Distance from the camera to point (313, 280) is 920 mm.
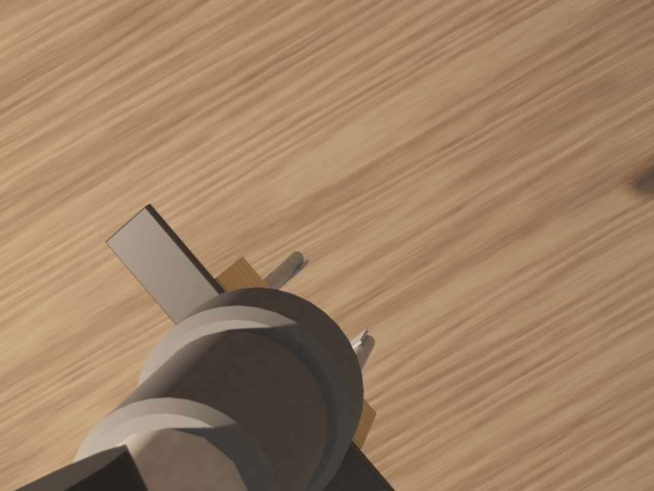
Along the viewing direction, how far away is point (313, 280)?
920 mm.
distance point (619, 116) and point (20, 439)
463 mm.
